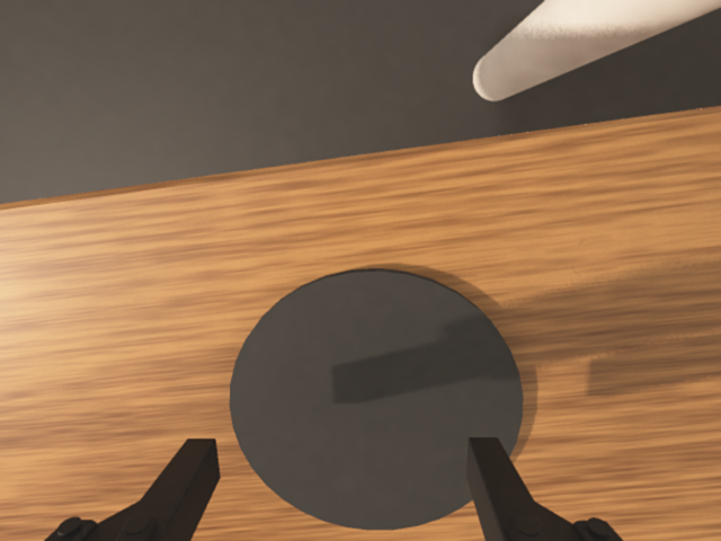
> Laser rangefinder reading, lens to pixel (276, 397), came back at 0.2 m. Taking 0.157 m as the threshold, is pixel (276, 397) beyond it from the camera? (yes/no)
Yes
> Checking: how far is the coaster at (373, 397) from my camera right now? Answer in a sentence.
The camera is 0.198 m from the coaster at (373, 397).
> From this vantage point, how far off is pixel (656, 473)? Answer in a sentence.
It's 0.208 m away.
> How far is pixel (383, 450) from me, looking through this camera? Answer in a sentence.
The depth is 0.205 m.
